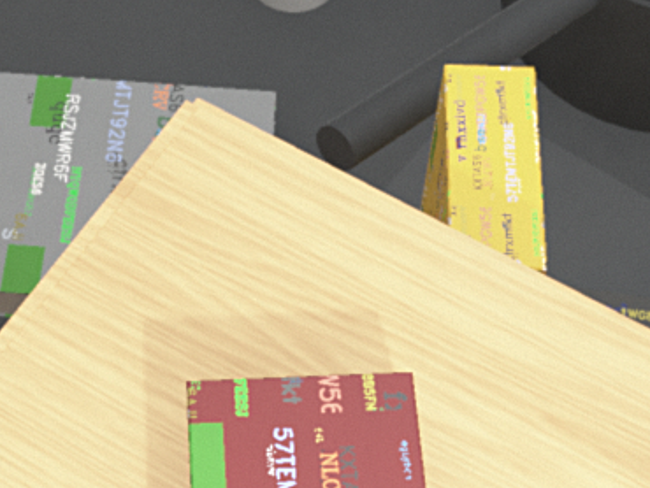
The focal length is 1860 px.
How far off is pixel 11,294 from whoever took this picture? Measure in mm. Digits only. 848
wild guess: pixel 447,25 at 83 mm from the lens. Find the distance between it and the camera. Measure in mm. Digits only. 971
